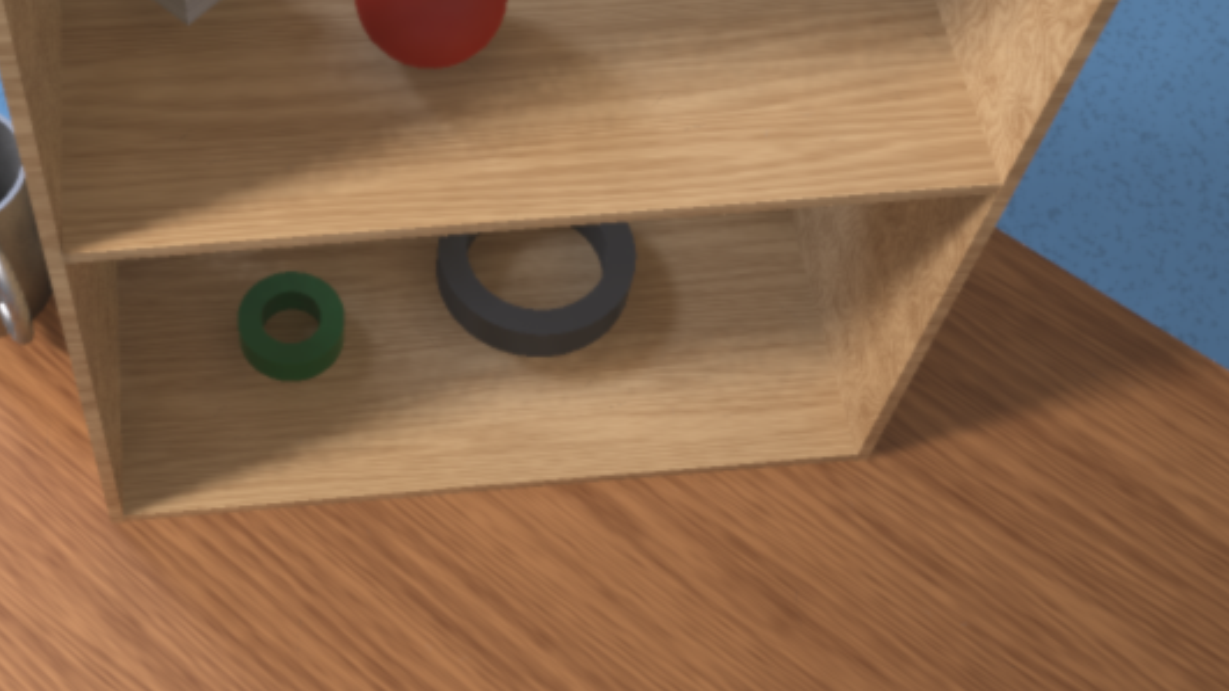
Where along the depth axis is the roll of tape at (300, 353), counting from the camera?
around 0.933 meters
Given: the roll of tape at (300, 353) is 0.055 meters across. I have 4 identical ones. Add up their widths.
0.22 meters
